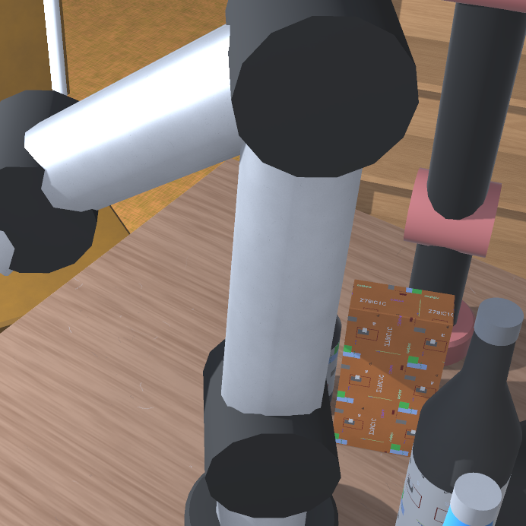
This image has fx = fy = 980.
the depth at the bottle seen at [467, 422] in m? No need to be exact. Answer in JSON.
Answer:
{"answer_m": 0.7}
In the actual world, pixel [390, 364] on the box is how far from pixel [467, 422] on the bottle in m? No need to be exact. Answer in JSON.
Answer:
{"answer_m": 0.18}
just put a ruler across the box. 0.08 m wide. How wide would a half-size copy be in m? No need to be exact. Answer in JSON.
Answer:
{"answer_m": 0.04}
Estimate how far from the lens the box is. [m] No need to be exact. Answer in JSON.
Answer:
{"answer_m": 0.8}
